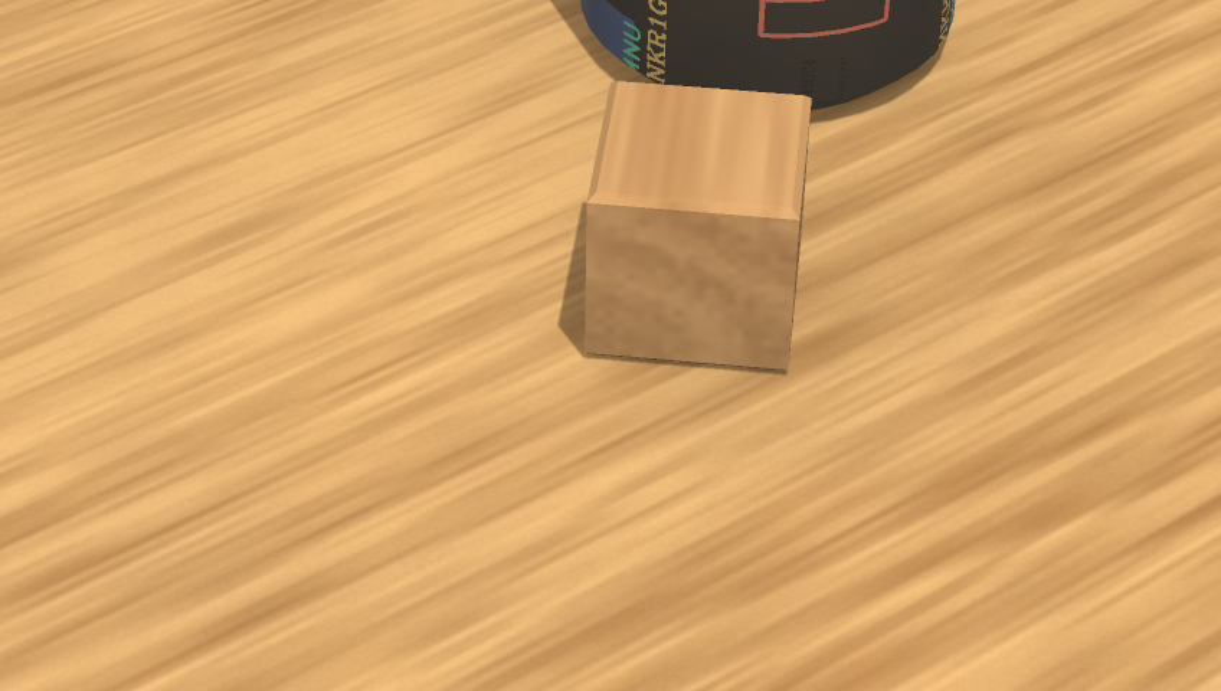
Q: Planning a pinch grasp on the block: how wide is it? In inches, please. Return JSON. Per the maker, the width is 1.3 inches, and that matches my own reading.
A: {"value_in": 1.3}
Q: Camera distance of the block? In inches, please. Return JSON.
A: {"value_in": 16.7}
